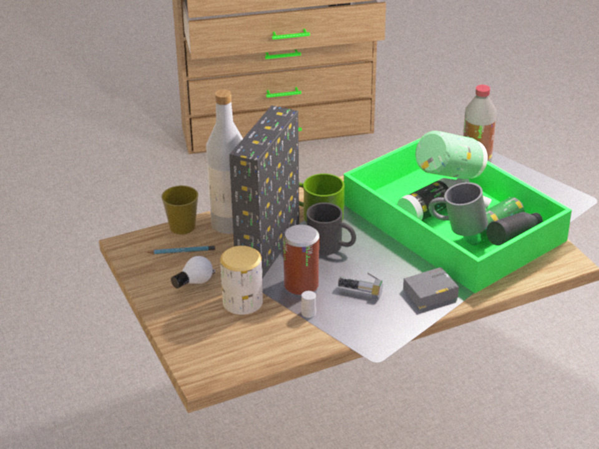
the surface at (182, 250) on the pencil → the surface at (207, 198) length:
1.29m
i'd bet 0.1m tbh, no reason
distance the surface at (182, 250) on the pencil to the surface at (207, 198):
1.29m
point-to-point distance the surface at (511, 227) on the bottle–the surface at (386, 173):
0.34m
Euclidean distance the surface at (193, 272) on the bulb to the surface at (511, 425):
1.01m
